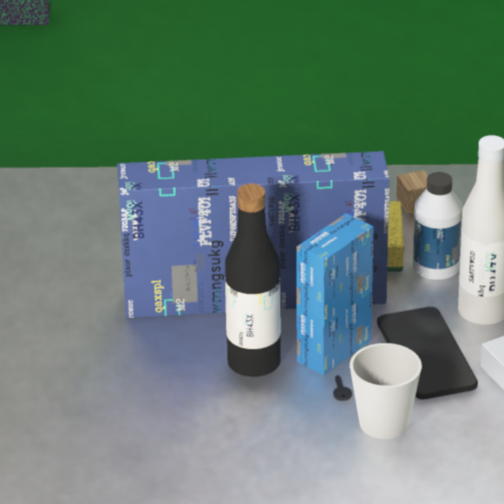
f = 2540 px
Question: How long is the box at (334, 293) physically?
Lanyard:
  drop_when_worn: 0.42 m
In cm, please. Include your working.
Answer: Depth ≈ 282.7 cm
Edge pixels: (334, 221), (334, 367)
Size in pixels = 367 - 221 = 146 px
Physical size = depth · size in pixels / focal length = 282.7 · 146 / 2540 = 16.2 cm
